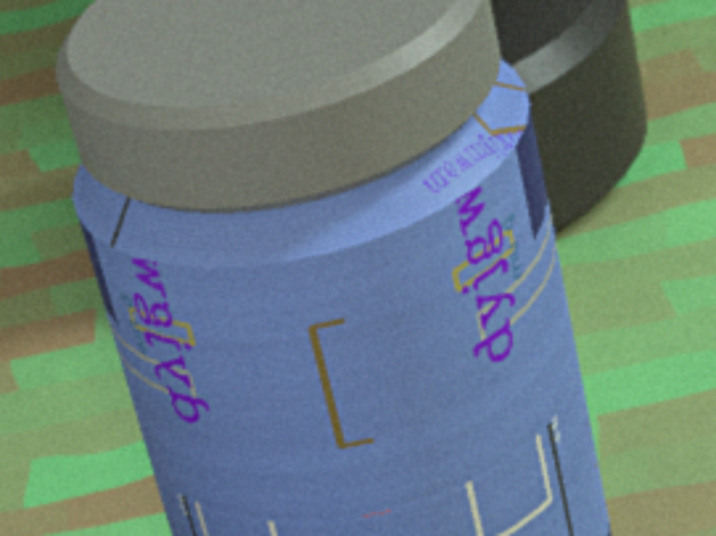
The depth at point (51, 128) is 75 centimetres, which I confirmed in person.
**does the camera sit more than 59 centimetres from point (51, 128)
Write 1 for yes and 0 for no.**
1

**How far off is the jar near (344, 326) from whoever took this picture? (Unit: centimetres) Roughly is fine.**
45

